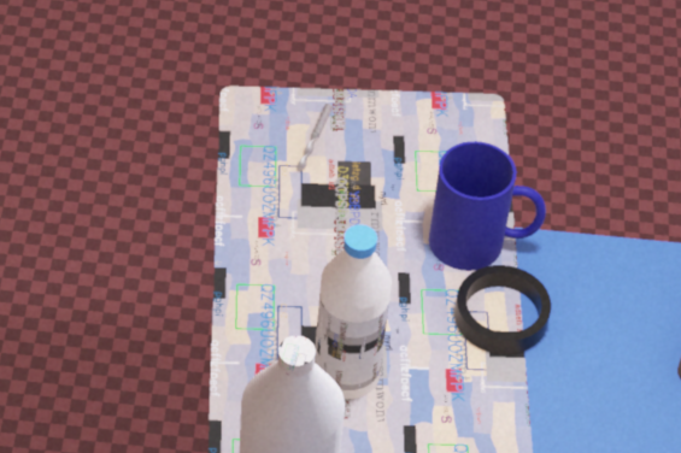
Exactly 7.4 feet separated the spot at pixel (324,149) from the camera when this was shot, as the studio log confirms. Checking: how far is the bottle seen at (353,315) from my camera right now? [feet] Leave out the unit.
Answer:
6.4
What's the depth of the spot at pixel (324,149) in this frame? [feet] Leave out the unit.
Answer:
7.4
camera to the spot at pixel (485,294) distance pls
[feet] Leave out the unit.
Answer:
7
